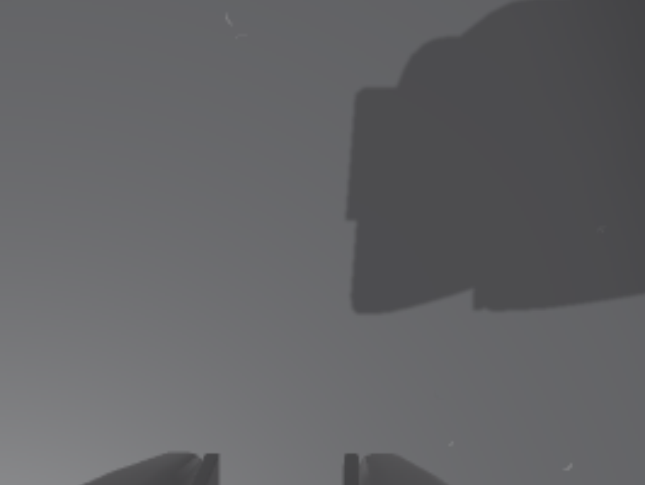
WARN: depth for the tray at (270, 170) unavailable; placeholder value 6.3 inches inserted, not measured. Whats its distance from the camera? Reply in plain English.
Estimated at 8.5 inches.
